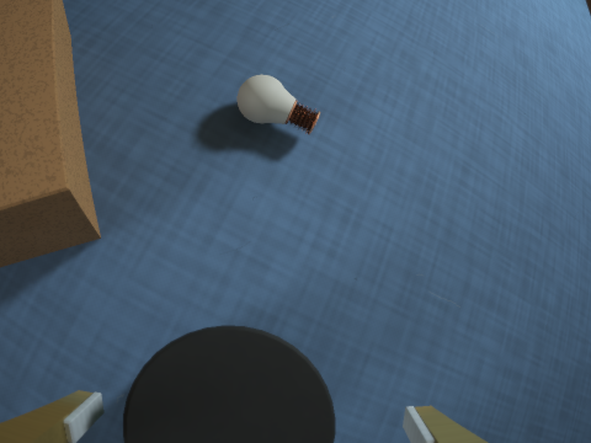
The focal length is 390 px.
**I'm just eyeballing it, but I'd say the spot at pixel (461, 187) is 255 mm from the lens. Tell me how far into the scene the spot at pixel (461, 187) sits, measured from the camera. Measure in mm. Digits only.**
227

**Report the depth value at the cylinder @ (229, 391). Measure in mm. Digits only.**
85

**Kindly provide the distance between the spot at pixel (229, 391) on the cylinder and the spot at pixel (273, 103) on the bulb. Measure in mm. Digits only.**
138

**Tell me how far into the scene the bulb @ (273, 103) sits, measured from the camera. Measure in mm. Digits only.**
184

